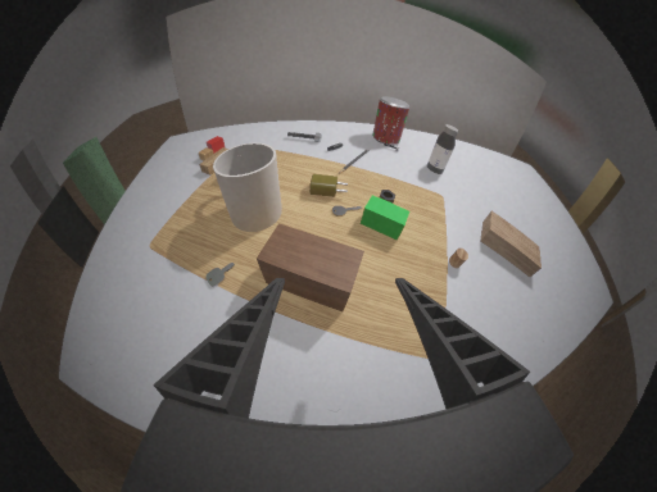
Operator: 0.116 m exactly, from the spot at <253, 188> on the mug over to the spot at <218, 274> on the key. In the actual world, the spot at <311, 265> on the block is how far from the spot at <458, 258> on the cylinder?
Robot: Approximately 0.211 m.
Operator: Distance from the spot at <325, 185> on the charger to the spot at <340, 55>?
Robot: Approximately 0.51 m.
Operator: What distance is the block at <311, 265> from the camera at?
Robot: Approximately 0.207 m.
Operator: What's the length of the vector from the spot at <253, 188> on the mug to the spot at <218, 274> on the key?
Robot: 0.116 m.
